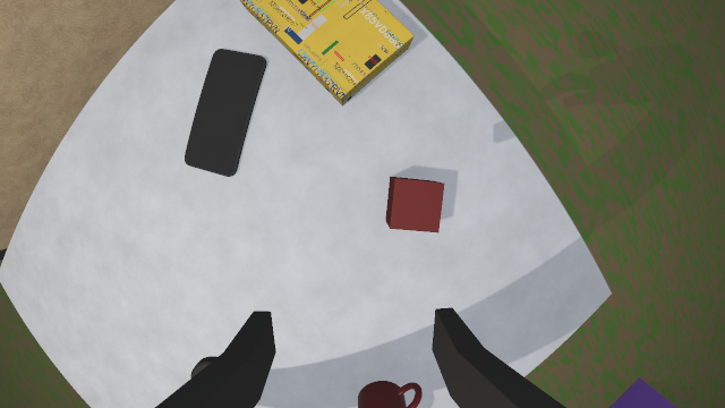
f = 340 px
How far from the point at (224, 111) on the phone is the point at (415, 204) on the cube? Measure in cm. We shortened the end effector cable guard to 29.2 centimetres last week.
26.4 centimetres

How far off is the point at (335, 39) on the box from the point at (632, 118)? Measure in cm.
148.9 centimetres

